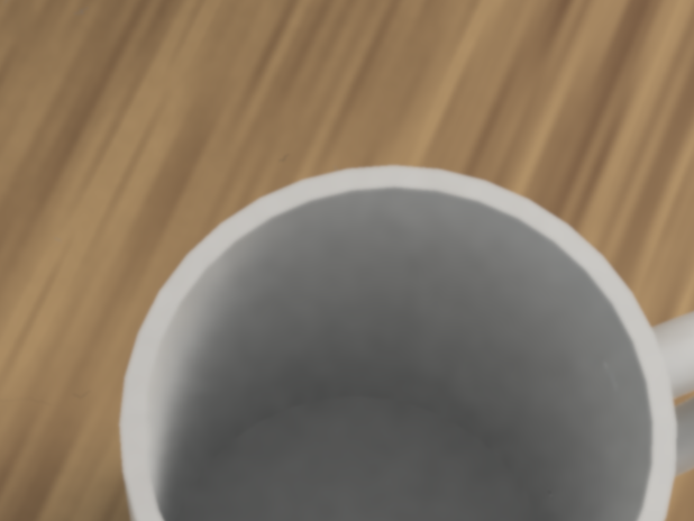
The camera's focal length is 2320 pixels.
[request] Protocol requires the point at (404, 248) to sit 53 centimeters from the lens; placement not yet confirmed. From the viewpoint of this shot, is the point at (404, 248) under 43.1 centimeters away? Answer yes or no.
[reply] yes
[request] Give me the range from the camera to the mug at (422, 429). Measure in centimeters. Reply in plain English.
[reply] The depth is 38.5 centimeters.
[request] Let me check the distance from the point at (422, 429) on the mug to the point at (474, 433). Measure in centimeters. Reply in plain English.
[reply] Close to 0.9 centimeters.
